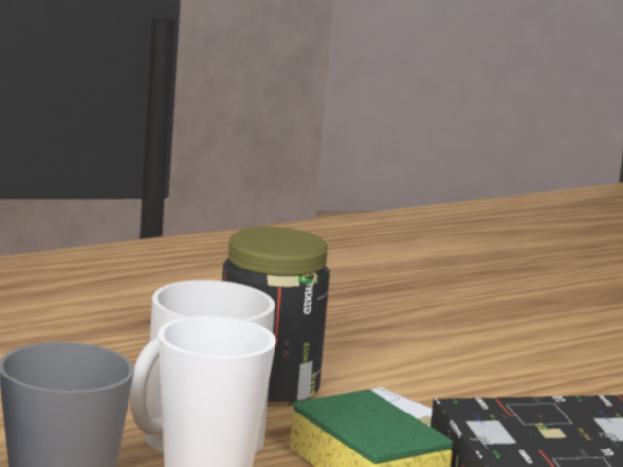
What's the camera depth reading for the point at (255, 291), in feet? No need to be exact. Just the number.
4
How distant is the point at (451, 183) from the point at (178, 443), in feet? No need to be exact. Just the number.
11
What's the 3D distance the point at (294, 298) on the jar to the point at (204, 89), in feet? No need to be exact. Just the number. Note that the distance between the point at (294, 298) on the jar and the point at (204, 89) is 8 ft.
8
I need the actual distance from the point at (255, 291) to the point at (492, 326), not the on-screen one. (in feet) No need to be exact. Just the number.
1
